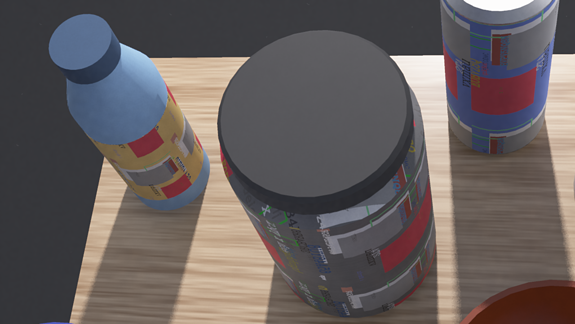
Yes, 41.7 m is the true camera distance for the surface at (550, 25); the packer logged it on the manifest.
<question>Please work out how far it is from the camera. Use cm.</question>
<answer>About 41.7 centimetres, going by the photo. Is 41.7 m a typo?</answer>
